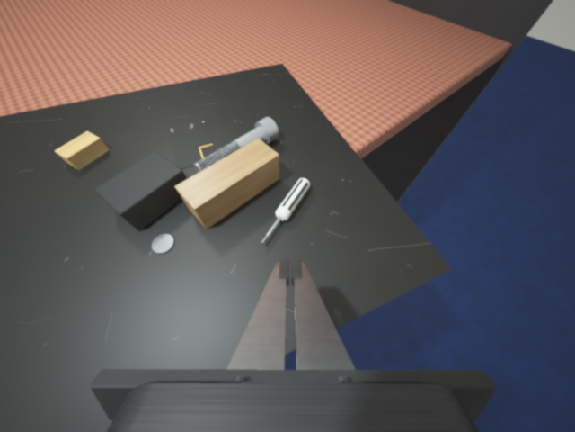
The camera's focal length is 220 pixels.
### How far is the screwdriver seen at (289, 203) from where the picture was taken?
9.7 inches.

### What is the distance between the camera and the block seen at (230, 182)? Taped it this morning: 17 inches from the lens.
17 inches.

